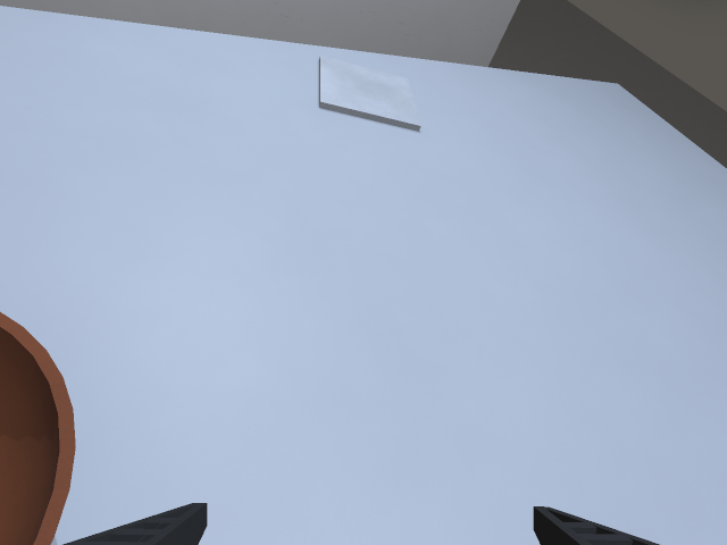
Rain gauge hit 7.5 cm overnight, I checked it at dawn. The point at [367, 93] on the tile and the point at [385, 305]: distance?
Approx. 18.5 cm.
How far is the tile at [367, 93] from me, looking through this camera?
Approx. 33 cm.
